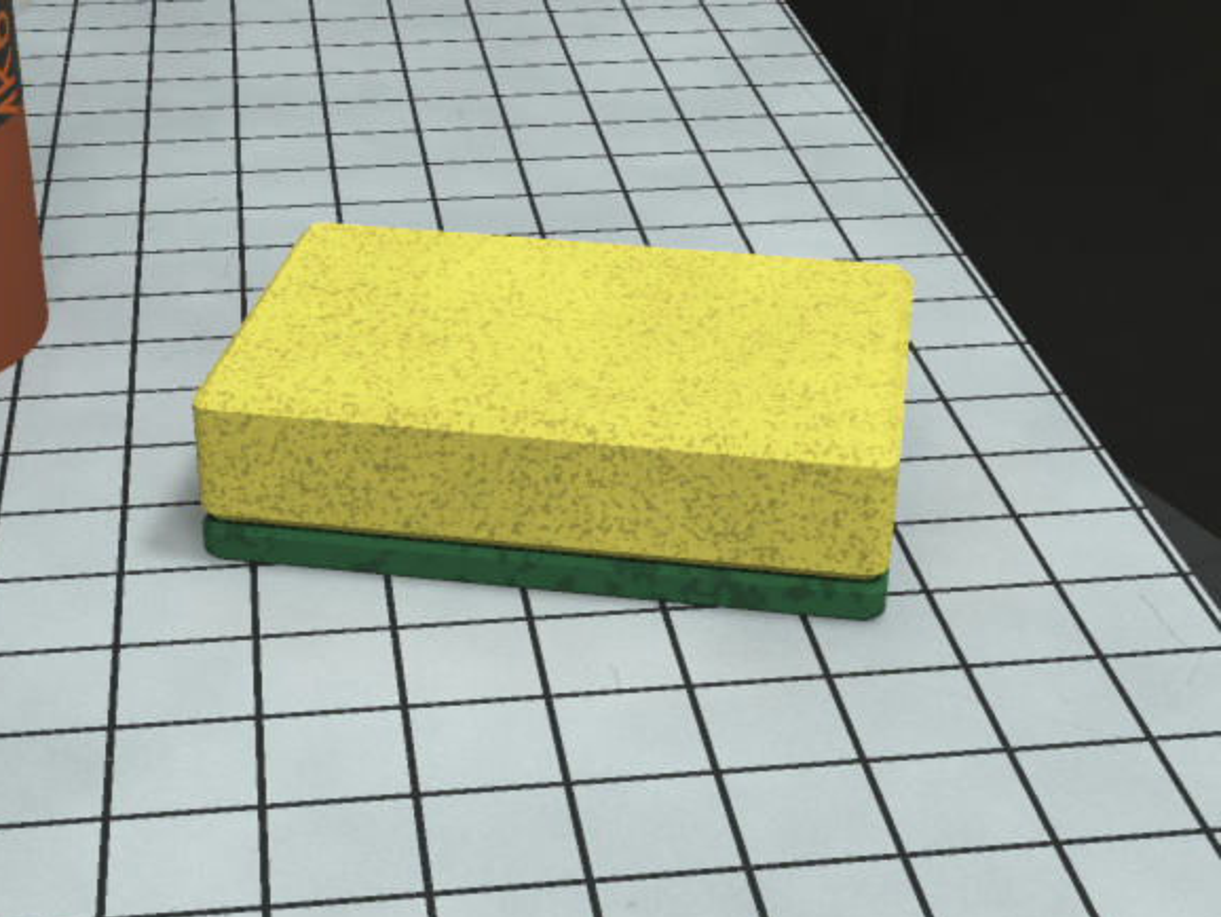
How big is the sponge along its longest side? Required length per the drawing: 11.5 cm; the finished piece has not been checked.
9.5 cm

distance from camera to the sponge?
30.1 cm

